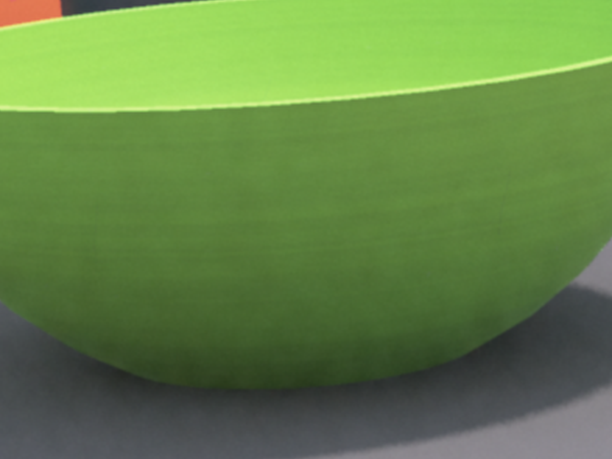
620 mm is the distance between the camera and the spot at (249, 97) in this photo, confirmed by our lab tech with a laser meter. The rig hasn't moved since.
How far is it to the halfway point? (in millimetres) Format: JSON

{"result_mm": 310}

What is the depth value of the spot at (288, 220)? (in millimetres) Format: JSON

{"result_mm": 492}

